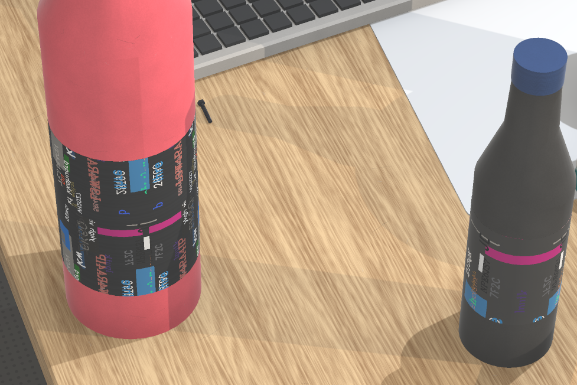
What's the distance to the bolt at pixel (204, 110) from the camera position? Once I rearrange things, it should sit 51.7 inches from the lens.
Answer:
55.8 inches
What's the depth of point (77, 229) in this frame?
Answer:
47.7 inches
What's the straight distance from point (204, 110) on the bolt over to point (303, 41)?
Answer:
4 inches
